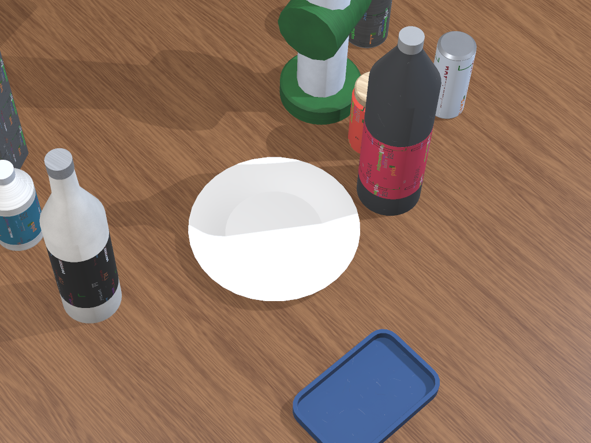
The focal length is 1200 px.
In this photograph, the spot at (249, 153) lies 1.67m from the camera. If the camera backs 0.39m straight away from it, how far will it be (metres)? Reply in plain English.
It works out to 2.06m.
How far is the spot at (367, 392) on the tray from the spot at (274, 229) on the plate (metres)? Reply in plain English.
0.26m
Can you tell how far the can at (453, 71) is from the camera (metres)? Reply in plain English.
1.62m from the camera.
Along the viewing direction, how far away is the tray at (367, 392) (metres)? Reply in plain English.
The camera is 1.47m from the tray at (367, 392).
